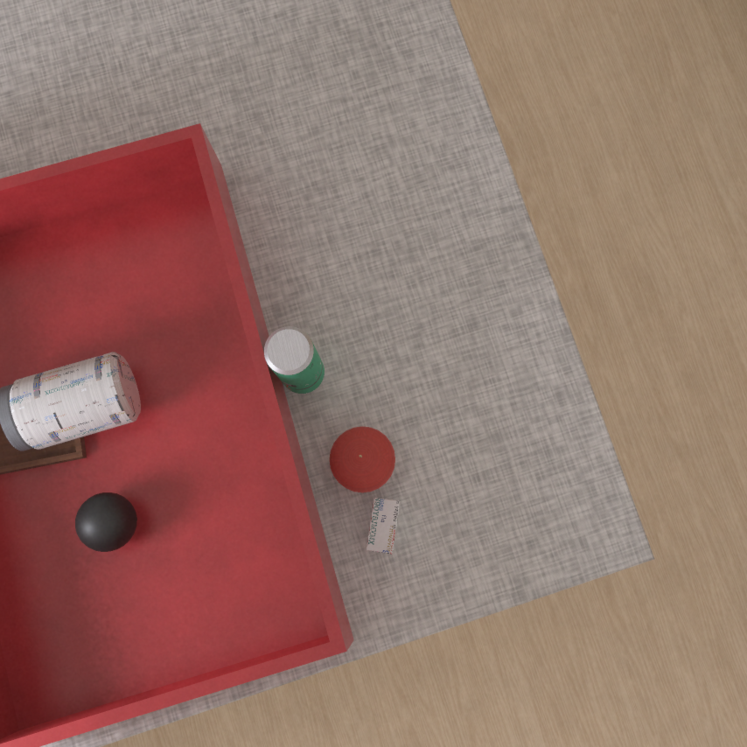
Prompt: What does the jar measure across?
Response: 81 mm

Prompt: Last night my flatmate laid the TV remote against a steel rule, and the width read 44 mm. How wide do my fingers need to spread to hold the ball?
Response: 65 mm

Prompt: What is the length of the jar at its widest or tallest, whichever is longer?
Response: 150 mm

